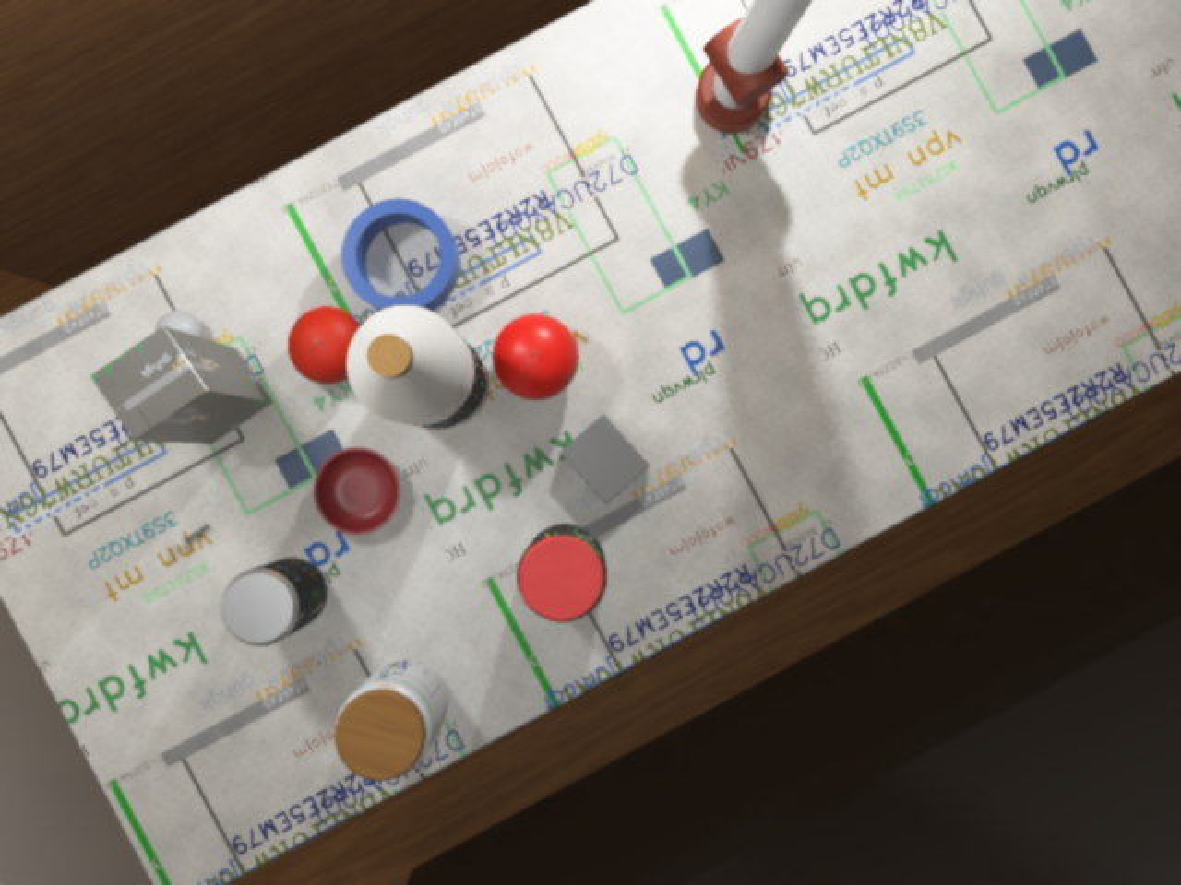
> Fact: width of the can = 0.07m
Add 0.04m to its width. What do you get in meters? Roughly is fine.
0.11m
